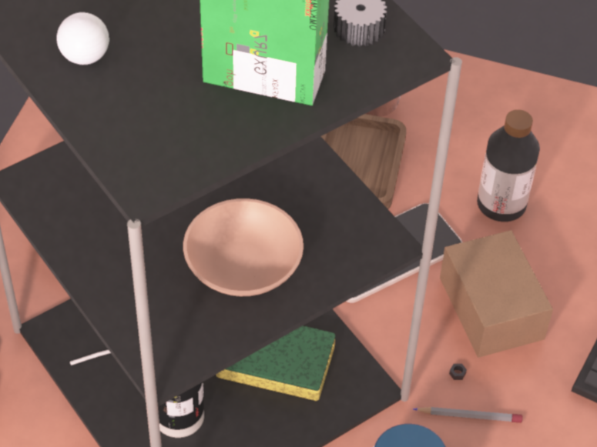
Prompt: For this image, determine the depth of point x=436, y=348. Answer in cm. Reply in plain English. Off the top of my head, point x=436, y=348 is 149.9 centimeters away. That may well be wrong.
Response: Somewhere near 163.1 centimeters.

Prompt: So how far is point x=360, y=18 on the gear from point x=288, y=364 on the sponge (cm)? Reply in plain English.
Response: Straight line: 50 centimeters.

